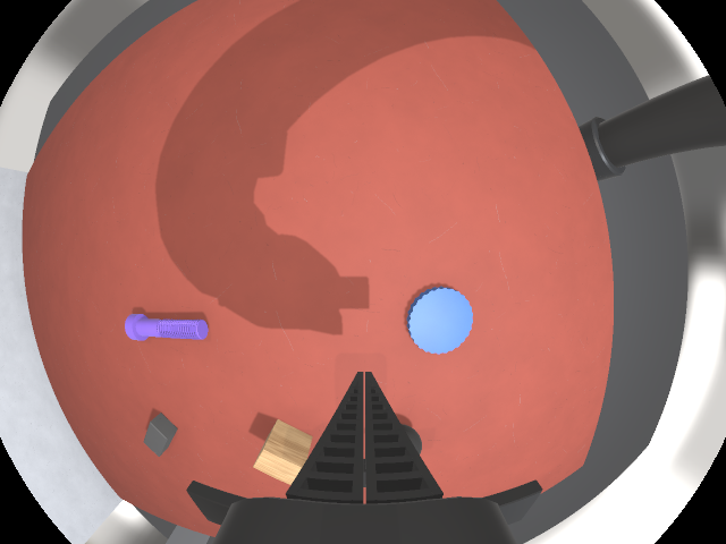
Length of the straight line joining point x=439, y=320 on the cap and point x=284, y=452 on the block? 19.1 cm
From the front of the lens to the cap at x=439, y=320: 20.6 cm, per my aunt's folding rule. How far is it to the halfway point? 10.3 cm
